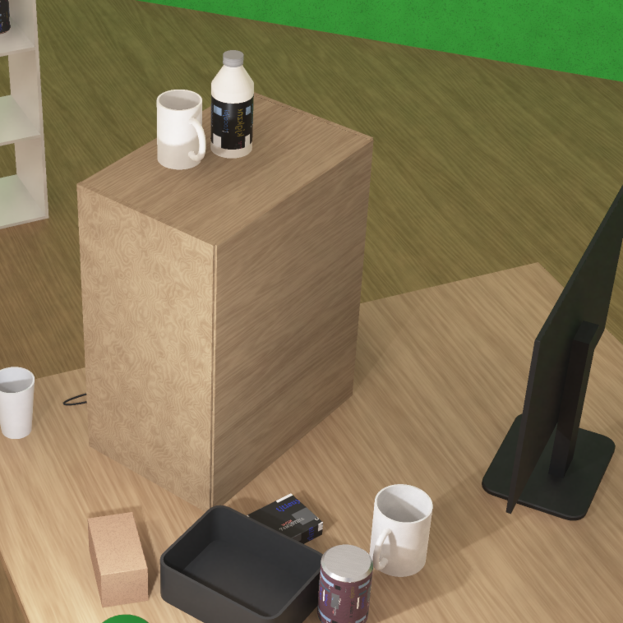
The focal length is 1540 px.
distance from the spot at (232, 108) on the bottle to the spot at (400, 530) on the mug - 2.2 ft
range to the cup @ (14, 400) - 8.2 ft
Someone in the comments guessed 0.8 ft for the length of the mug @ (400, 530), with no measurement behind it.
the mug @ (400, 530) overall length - 0.4 ft
